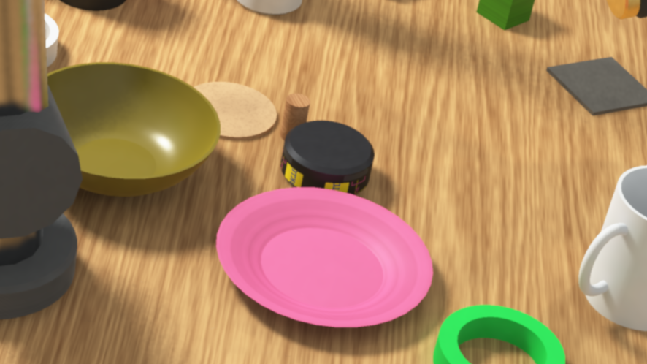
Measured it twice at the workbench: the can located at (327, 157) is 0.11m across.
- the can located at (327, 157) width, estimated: 0.11m.
